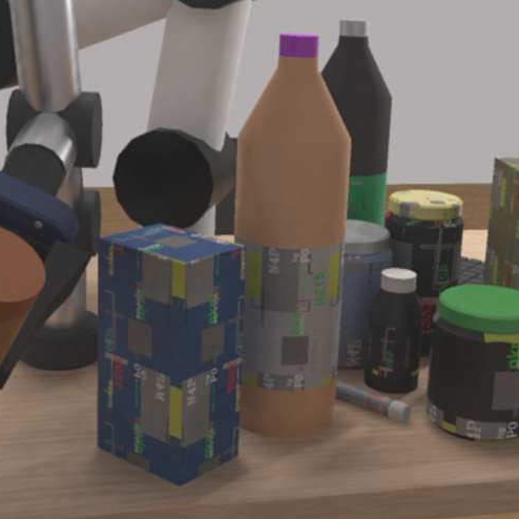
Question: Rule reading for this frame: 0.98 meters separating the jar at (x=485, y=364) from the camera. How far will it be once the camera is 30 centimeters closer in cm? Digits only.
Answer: 68

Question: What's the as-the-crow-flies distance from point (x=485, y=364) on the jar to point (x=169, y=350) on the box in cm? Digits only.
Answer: 31.9

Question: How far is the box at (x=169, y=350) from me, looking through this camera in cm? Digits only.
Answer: 87.7

